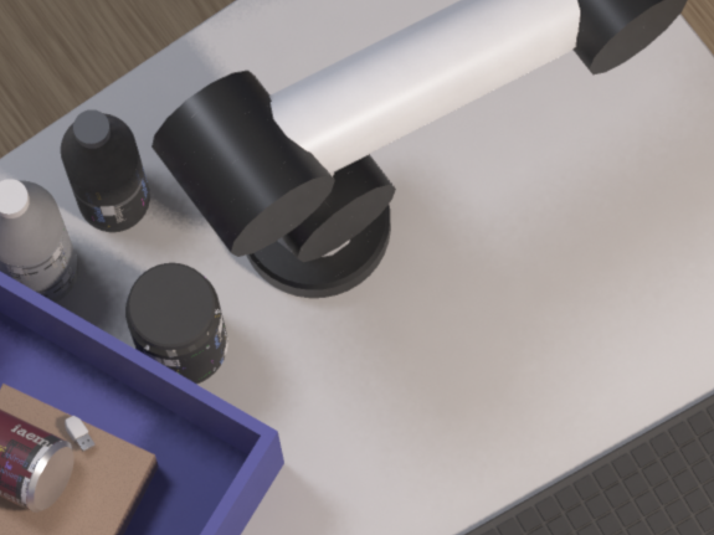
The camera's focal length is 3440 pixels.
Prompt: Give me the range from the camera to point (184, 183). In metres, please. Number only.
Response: 2.74

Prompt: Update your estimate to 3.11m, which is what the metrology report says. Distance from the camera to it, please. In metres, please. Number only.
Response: 3.11

